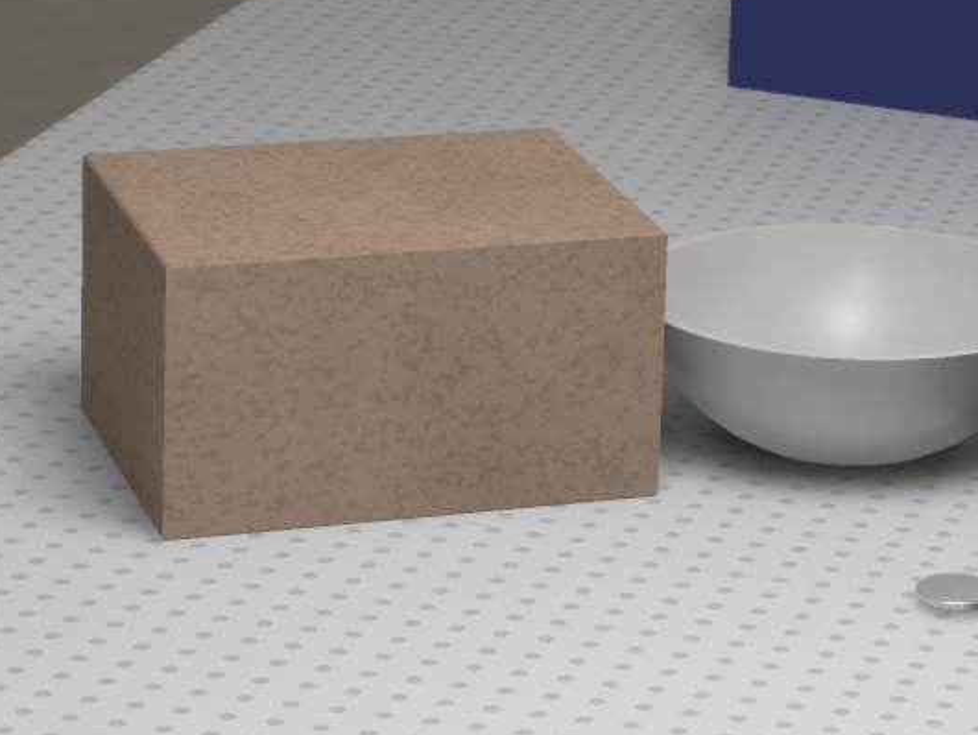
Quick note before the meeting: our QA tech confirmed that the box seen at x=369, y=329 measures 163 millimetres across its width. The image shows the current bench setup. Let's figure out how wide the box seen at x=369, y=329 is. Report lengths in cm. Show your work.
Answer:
Actual span ≈ 16.3 cm (given)
There's nothing to calculate: the width is 16.3 cm.
